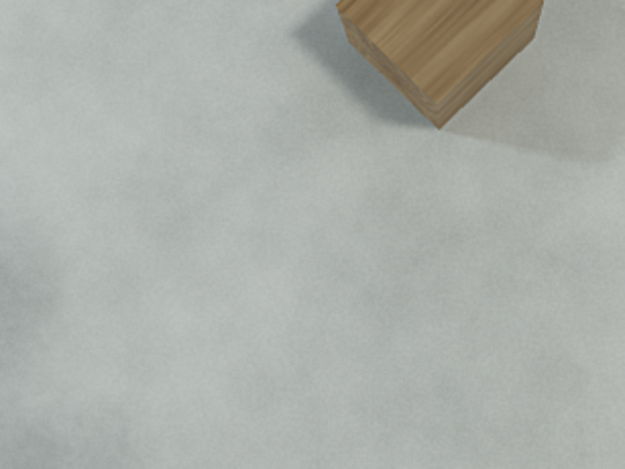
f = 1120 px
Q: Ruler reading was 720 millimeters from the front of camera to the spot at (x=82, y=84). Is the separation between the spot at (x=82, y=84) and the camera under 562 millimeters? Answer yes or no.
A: no
